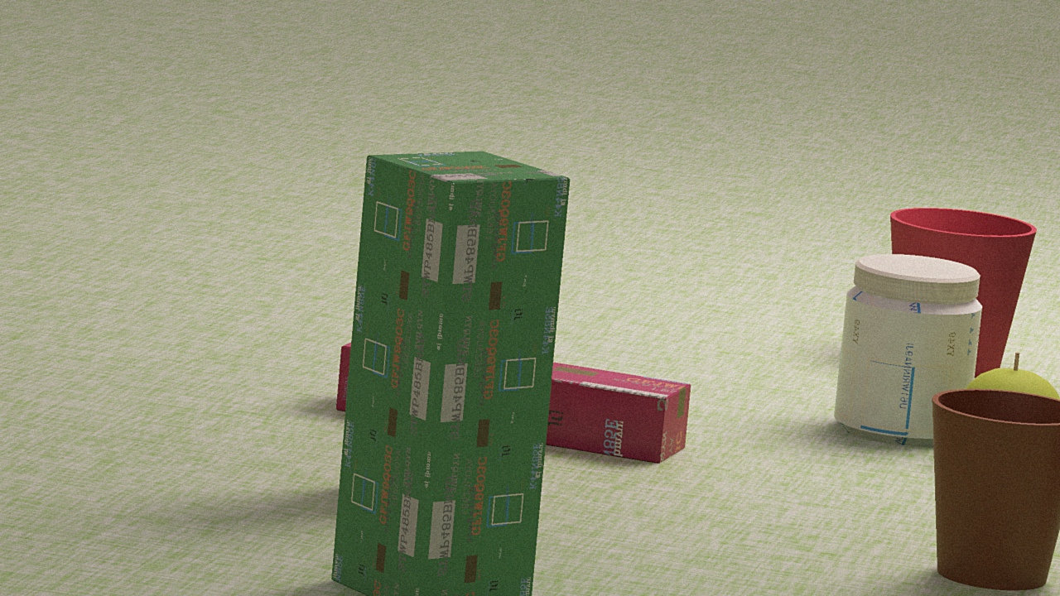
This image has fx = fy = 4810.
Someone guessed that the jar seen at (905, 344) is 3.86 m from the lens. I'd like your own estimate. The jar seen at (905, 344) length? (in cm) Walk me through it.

Depth ≈ 277.2 cm
Endpoints: (899, 443), (918, 256)
Apparent size = √((918 − 899)² + (443 − 256)²) = 188 px
Physical size = depth × apparent size ÷ focal length = 277.2 × 188 ÷ 4810 = 10.8 cm
